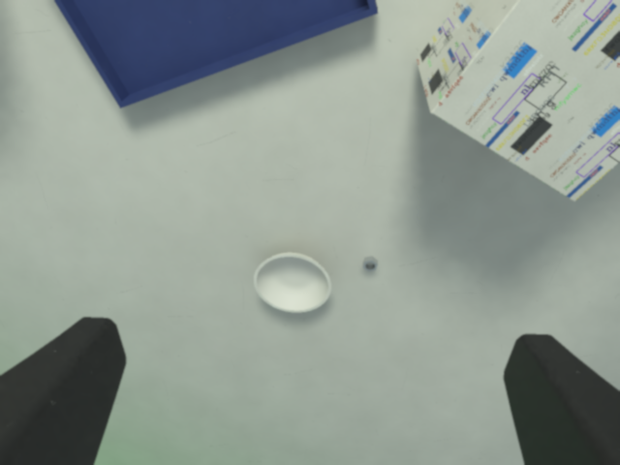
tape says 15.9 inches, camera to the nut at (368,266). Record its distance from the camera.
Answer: 15.9 inches from the camera.
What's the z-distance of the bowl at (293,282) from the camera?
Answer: Depth: 16.6 inches.
